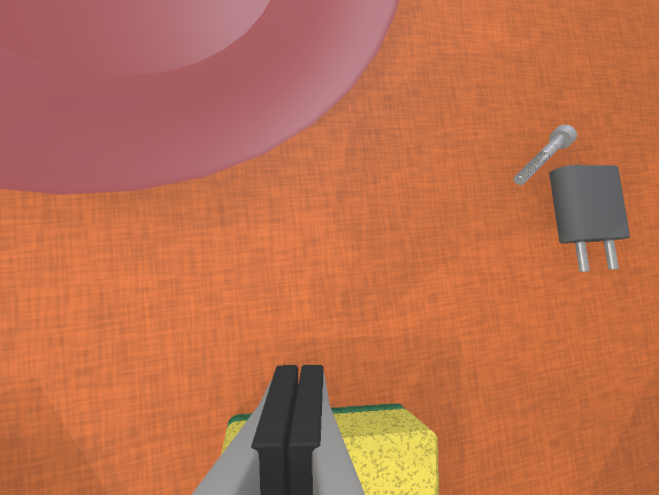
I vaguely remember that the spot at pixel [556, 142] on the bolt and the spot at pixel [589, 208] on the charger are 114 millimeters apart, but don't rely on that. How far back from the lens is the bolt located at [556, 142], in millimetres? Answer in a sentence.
The distance between the lens and the bolt located at [556, 142] is 173 millimeters.

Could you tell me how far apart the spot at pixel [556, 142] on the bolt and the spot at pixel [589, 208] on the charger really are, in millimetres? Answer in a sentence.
From the spot at pixel [556, 142] on the bolt to the spot at pixel [589, 208] on the charger it is 39 millimeters.

